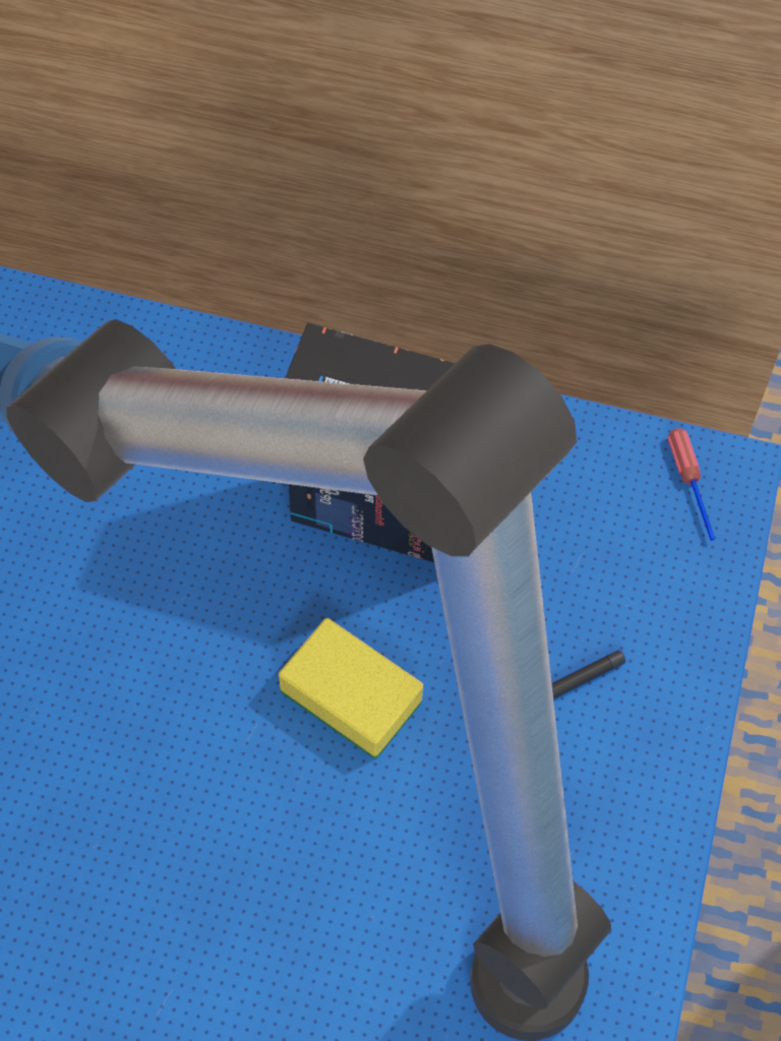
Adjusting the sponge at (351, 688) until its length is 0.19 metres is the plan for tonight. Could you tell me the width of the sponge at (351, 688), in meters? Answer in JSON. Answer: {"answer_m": 0.07}
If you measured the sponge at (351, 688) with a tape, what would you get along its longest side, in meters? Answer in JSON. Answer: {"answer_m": 0.1}
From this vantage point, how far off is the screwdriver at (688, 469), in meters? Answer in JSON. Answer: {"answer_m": 1.58}
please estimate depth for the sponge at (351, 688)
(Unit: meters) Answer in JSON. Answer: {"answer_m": 1.46}
